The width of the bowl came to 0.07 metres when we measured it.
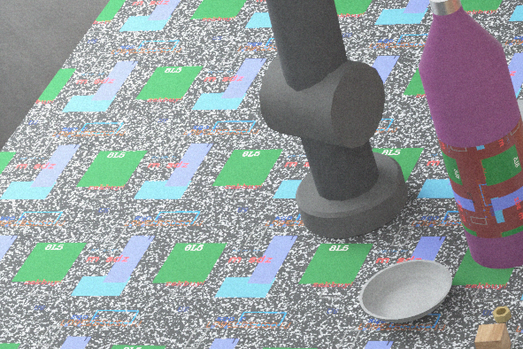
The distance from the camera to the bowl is 2.13 metres.
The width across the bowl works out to 0.07 metres.
